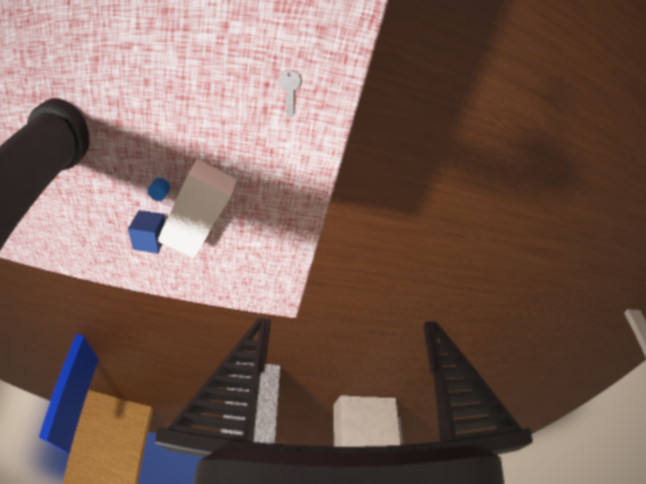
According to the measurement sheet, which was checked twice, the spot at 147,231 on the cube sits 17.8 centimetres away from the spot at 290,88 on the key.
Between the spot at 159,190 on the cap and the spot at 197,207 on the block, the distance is 4 centimetres.
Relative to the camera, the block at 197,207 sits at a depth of 27.1 centimetres.
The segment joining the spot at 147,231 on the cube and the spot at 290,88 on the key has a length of 17.8 centimetres.
